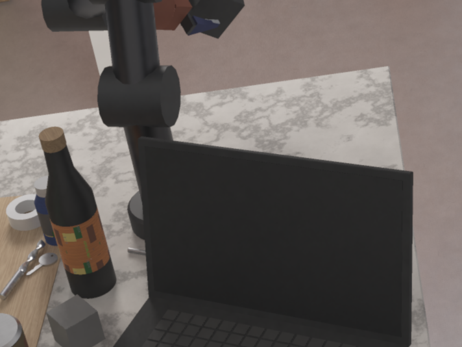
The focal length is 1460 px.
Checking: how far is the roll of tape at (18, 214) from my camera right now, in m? 1.98 m.
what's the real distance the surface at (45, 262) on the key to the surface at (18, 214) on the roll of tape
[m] 0.1 m.
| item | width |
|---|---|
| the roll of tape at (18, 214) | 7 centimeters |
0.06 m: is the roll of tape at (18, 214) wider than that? Yes.
